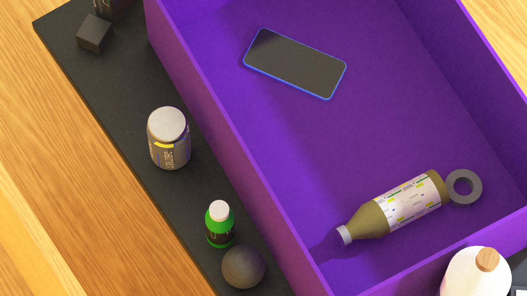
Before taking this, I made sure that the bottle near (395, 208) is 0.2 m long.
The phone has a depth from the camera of 2.5 m.
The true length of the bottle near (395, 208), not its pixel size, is 0.2 m.
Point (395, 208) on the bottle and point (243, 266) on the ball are 0.3 m apart.
